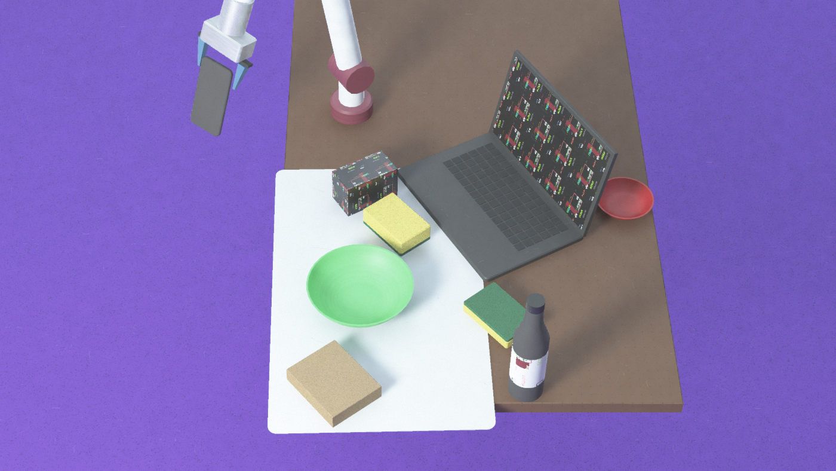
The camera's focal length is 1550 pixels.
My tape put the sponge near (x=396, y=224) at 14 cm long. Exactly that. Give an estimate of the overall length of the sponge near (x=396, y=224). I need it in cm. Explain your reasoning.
Physical size = 14.0 cm (from the question)
No estimate is needed, so the answer is 14.0 cm.
